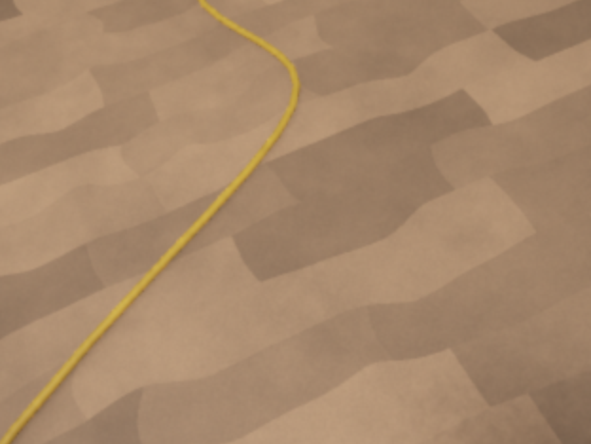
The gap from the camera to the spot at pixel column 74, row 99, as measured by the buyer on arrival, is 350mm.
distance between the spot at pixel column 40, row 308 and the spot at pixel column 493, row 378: 177mm
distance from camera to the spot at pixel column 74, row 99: 350mm
